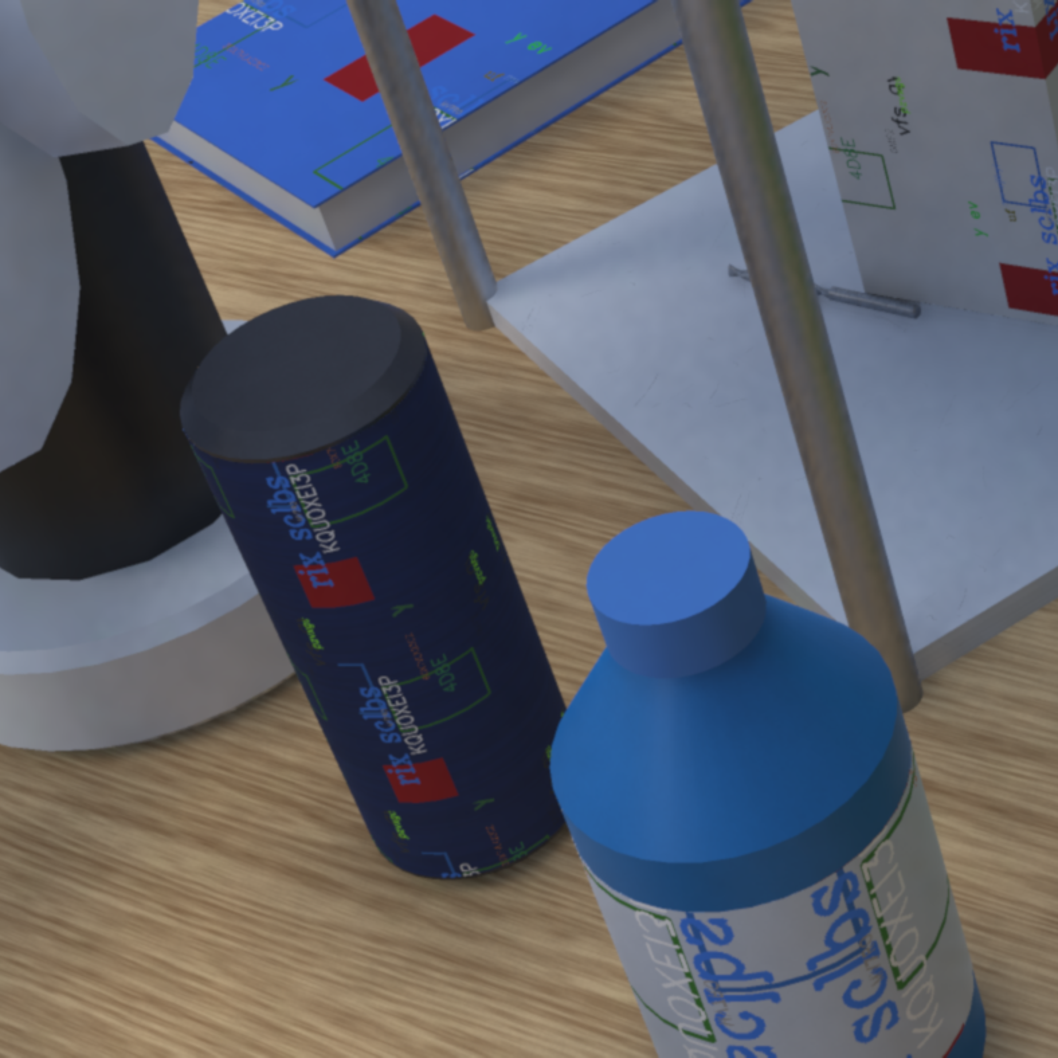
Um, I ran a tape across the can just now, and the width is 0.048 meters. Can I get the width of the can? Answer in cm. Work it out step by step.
Real size = 4.8 cm (from the question)
Answer: 4.8 cm
